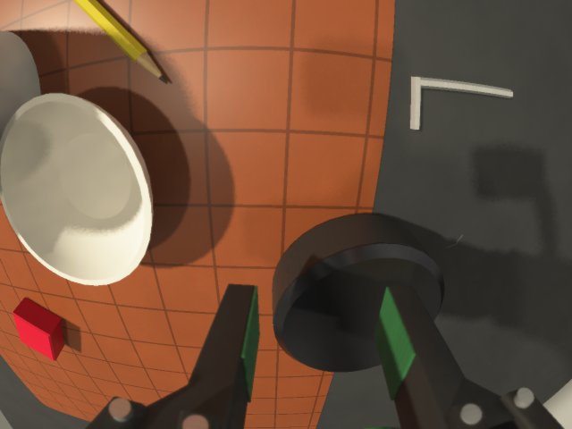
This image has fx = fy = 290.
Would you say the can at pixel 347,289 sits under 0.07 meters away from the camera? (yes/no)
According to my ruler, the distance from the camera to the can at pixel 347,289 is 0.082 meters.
No.

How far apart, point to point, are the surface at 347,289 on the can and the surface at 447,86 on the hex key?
I get 0.073 meters.

